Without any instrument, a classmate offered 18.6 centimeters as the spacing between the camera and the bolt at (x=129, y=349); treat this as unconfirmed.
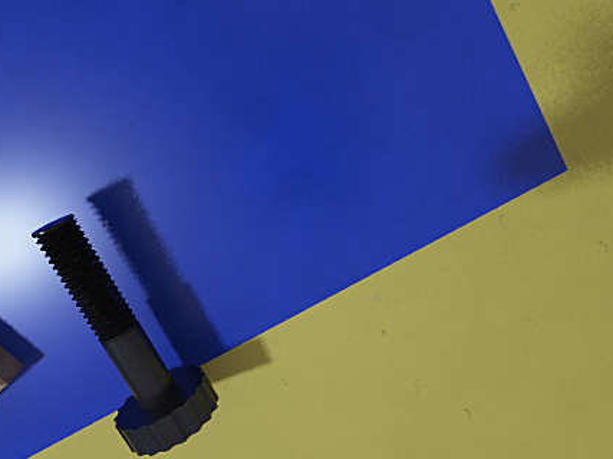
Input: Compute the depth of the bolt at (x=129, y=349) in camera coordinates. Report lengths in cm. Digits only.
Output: 21.7
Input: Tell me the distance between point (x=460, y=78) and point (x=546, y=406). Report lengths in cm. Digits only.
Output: 14.3
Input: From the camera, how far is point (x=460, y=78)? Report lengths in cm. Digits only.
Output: 20.4
